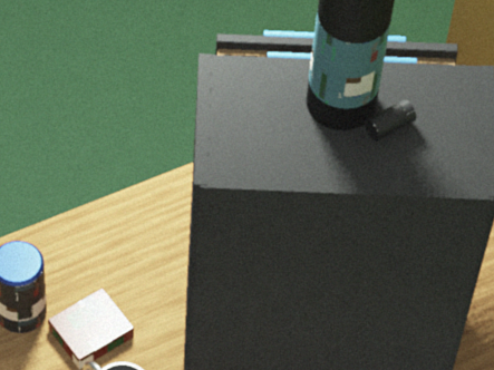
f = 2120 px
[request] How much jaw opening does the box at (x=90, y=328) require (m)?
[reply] 0.09
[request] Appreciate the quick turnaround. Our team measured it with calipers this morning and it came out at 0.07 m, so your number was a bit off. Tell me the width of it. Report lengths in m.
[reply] 0.07
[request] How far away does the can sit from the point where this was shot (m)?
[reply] 2.11
